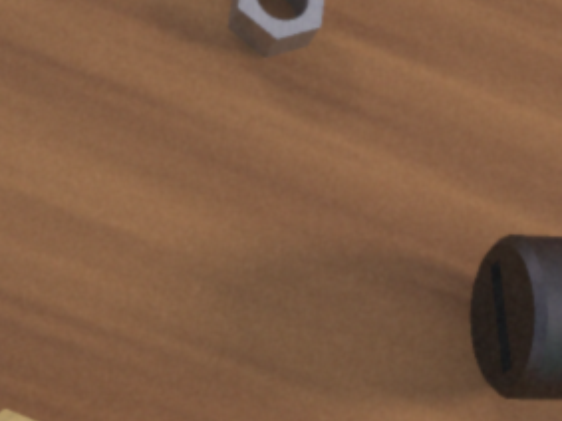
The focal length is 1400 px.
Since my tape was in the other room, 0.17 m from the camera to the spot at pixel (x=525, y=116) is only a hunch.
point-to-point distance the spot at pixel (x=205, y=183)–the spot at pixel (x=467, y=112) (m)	0.045
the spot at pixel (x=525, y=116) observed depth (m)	0.223
